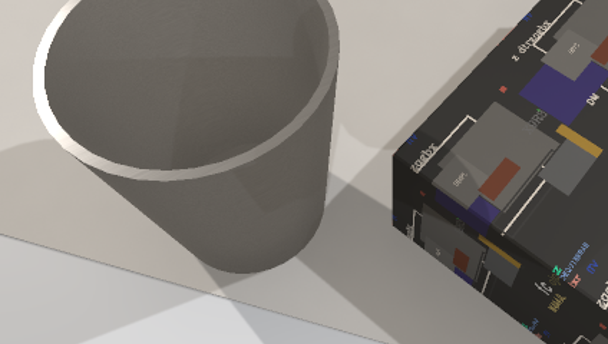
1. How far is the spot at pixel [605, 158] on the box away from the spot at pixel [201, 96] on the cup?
approximately 0.151 metres
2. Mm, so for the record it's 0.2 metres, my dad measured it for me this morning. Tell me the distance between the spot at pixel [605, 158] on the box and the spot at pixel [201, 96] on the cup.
0.2 metres
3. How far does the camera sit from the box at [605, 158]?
approximately 0.285 metres
